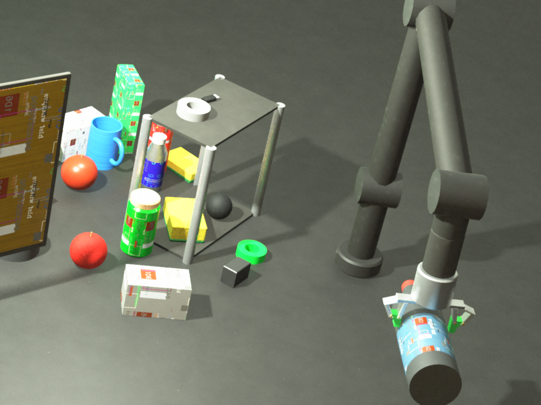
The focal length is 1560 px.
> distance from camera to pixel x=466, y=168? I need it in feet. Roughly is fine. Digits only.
9
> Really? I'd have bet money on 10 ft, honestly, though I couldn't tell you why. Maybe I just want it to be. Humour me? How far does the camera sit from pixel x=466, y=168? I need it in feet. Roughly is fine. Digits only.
9
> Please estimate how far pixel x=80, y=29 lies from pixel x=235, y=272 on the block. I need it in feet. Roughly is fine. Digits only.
4
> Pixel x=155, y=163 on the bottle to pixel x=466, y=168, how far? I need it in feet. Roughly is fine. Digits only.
3
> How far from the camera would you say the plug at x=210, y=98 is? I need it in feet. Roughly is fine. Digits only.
11
